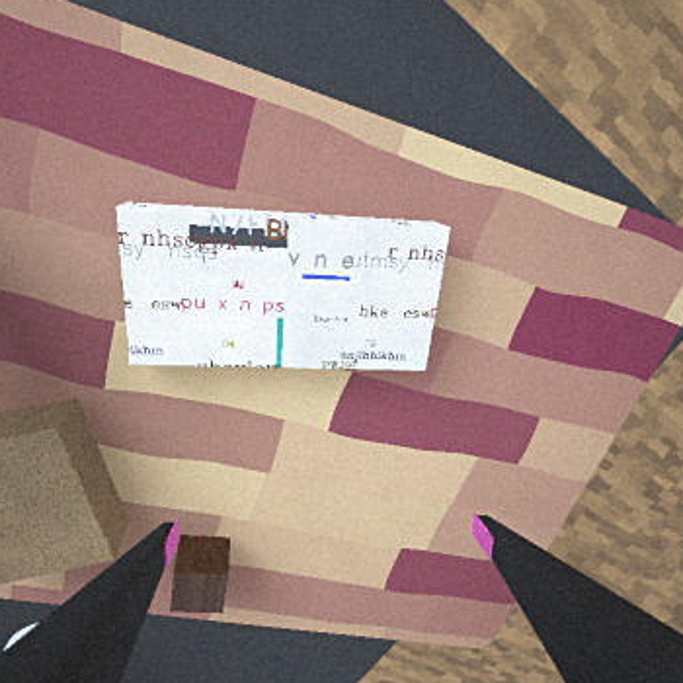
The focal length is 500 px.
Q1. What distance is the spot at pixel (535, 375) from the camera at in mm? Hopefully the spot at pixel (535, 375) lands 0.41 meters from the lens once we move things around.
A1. 364

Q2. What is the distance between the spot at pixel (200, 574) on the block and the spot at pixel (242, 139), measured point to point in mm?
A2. 278

